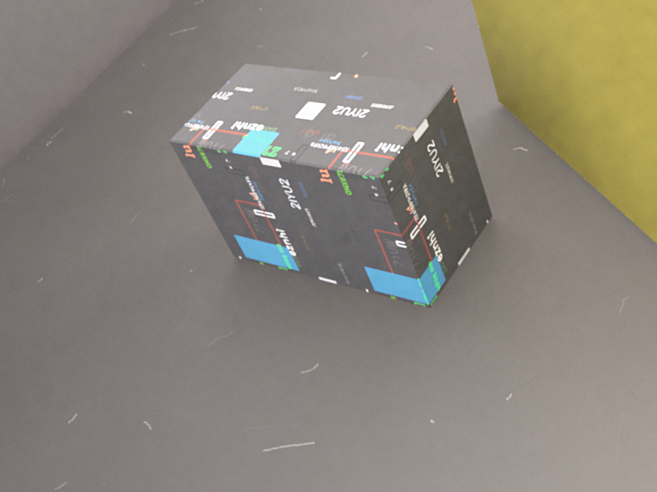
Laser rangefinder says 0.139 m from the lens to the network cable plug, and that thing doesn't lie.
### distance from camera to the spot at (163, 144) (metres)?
0.607

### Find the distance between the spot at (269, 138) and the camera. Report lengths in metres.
0.423

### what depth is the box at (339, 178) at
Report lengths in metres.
0.393

